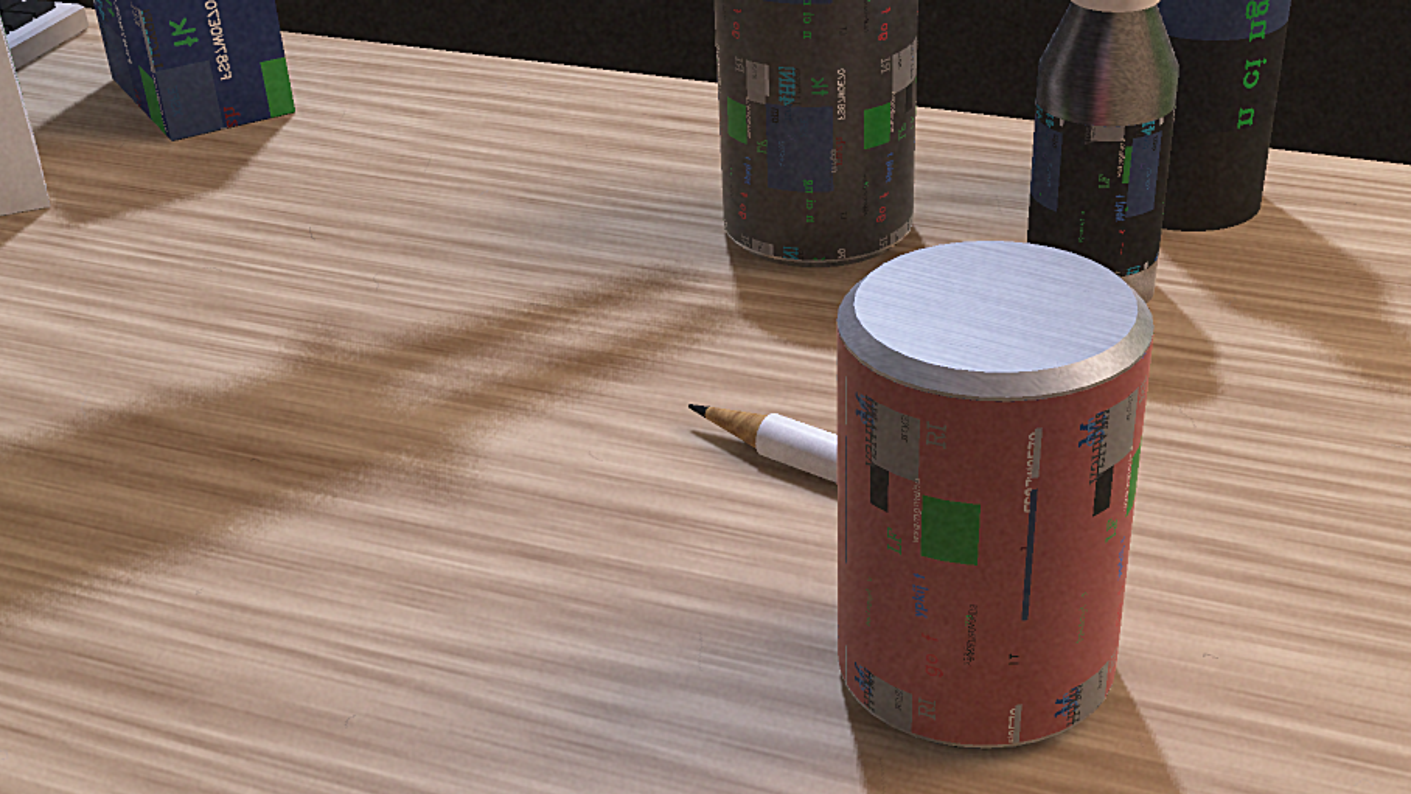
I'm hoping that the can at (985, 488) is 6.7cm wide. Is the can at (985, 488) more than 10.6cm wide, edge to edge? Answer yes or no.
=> No.
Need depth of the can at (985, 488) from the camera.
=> 41.3cm.
